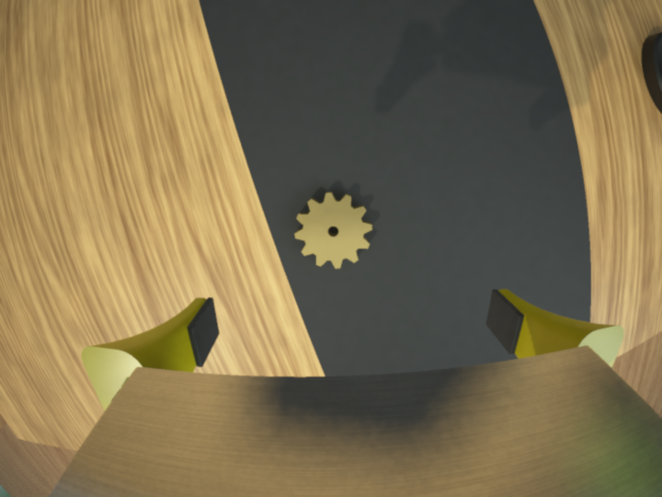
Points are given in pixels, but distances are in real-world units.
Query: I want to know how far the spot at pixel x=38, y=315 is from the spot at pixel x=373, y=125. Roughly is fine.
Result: It's about 0.39 meters.
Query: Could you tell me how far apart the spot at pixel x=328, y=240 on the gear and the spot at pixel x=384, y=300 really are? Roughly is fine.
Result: 0.06 meters or so.
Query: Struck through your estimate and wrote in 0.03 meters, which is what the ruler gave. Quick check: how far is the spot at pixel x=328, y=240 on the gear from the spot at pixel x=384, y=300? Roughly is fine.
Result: Based on your figure, 0.03 meters.
